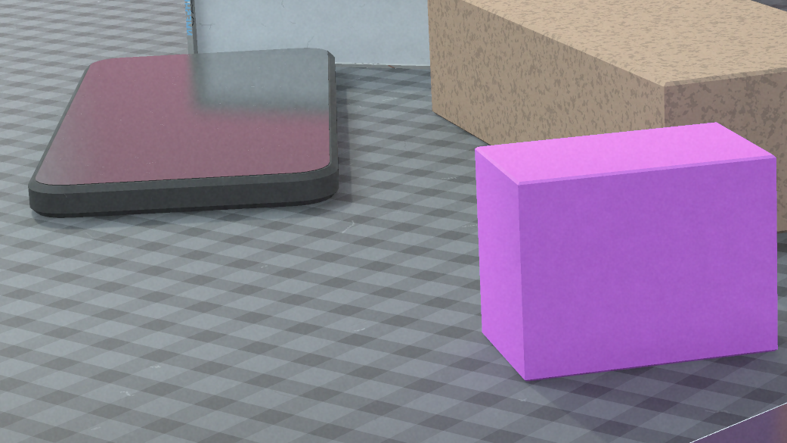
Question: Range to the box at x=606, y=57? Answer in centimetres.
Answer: 51.5

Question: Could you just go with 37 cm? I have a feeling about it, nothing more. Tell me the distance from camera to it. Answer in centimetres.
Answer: 51.5

